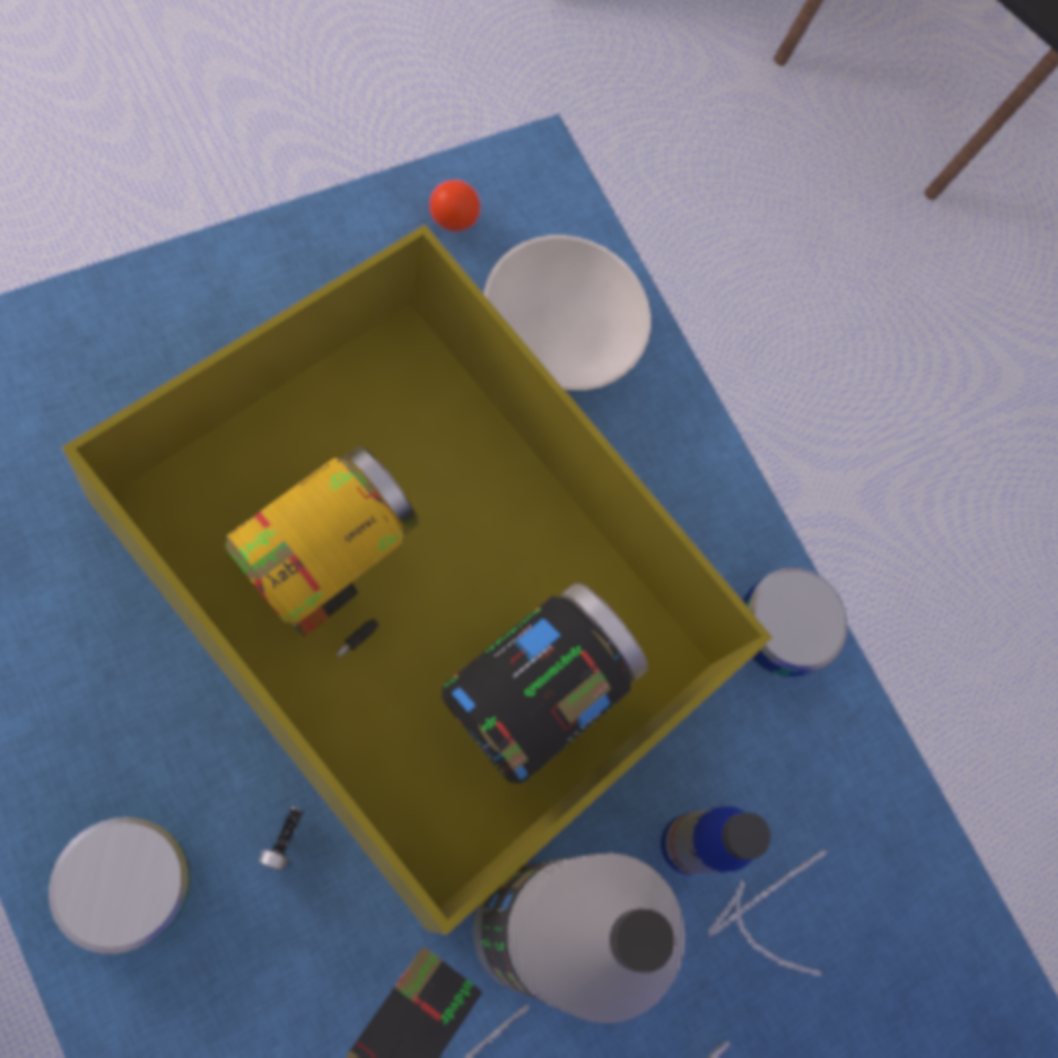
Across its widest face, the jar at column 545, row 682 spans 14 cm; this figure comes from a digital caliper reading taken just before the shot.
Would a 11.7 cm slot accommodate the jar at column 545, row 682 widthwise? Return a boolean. False
